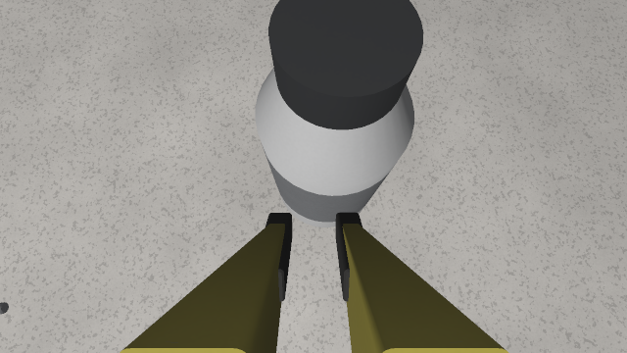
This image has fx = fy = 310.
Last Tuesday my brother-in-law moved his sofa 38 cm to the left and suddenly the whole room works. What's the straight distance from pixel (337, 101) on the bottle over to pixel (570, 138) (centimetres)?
16.6 cm.
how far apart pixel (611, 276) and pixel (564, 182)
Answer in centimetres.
4.5 cm.
